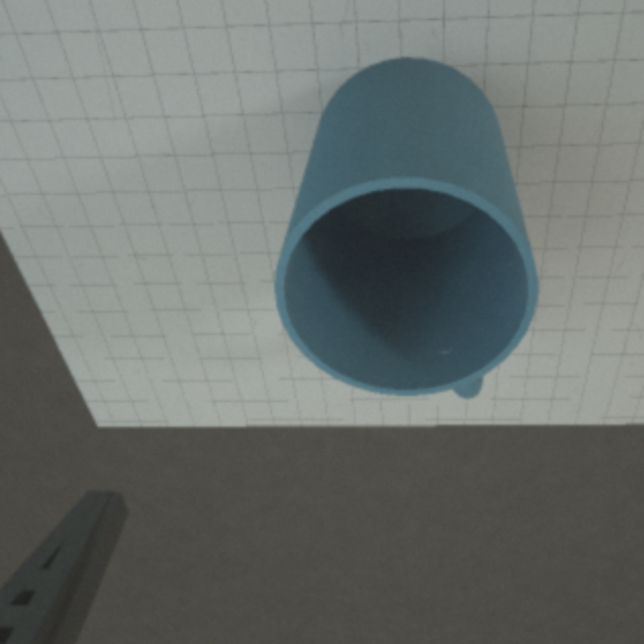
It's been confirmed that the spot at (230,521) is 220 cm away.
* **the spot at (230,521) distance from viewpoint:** 220 cm
